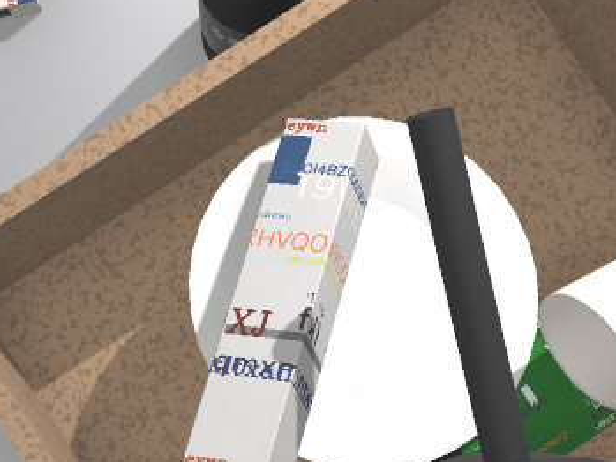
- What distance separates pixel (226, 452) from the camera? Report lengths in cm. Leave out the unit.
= 83.9
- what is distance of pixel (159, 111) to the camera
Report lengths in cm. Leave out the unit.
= 88.4
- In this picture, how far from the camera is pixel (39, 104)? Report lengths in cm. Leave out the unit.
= 105.5
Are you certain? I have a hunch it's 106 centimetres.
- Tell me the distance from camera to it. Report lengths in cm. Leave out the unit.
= 105.5
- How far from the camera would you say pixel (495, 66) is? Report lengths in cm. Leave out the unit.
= 106.6
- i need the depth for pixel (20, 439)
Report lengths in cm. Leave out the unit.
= 85.7
